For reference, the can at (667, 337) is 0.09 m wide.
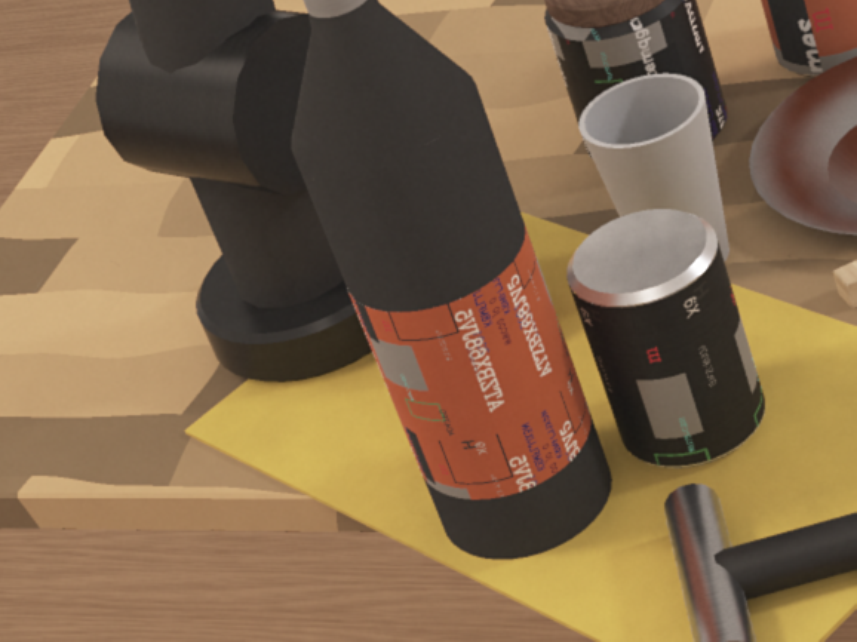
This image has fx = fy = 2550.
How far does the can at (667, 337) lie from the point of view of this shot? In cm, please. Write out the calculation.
Actual size = 9.0 cm (your figure)
Edge pixels: (596, 362), (738, 315)
Size in the image = √((738 - 596)² + (362 - 315)²) = 150 px
Distance = focal length · actual size / size in the image = 2550 · 9.0 / 150 = 153.0 cm
